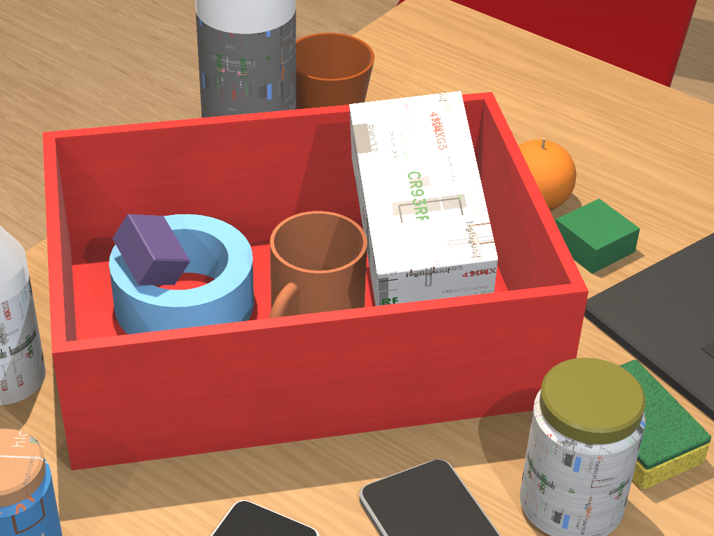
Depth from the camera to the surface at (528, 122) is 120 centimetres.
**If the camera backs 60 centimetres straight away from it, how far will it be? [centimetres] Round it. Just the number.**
180

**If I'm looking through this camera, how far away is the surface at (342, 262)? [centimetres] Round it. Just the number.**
98

